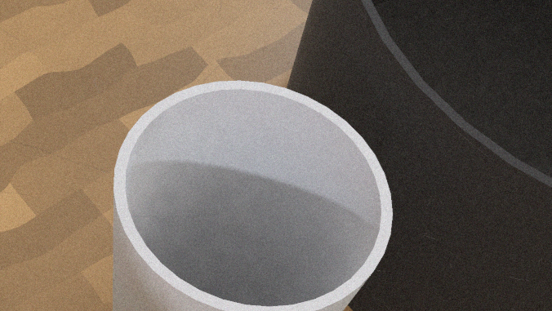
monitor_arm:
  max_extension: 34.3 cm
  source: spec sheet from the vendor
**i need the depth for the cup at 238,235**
40.3 cm

